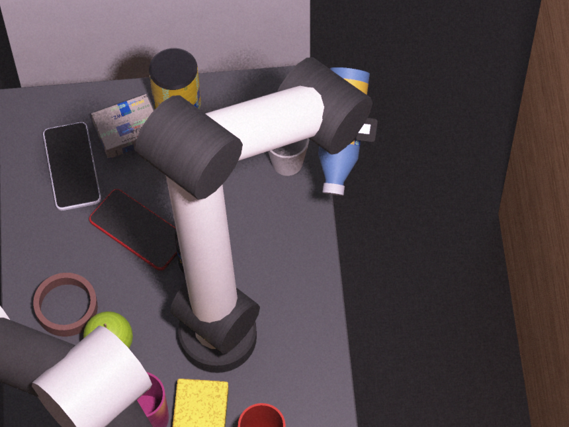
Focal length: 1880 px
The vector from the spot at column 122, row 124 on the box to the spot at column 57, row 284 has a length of 27 cm.
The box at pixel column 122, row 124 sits 290 cm from the camera.
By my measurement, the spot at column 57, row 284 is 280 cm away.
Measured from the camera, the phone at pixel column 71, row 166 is 289 cm away.
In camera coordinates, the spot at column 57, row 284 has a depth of 280 cm.
